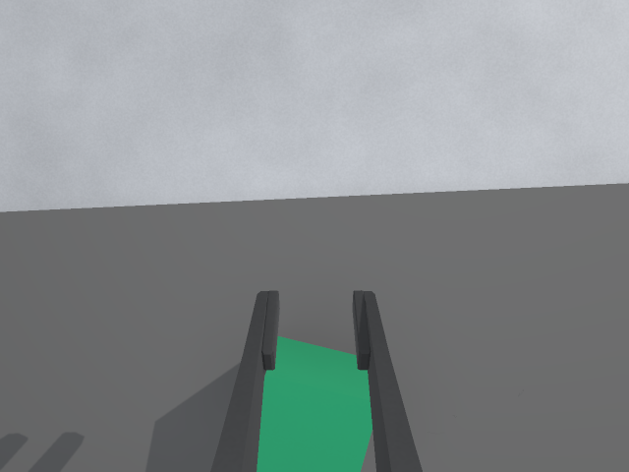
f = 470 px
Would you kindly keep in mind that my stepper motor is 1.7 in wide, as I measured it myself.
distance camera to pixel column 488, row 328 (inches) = 7
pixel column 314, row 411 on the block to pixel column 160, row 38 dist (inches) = 5
